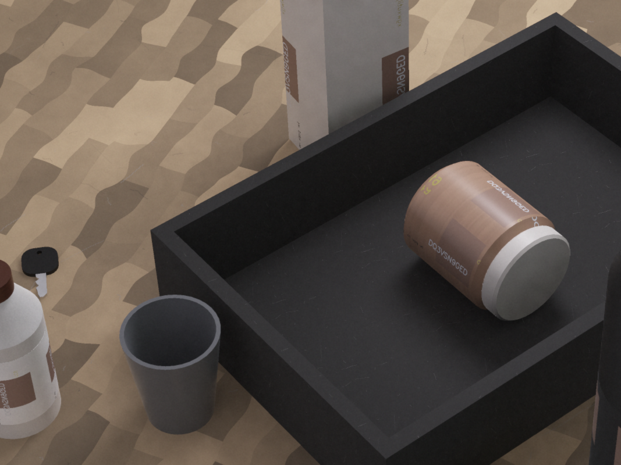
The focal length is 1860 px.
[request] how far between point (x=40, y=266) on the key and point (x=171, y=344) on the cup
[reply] About 0.5 ft
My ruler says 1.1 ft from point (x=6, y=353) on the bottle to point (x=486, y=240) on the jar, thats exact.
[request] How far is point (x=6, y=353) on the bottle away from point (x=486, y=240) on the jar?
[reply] 1.1 ft
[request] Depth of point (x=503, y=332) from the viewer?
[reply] About 4.3 ft
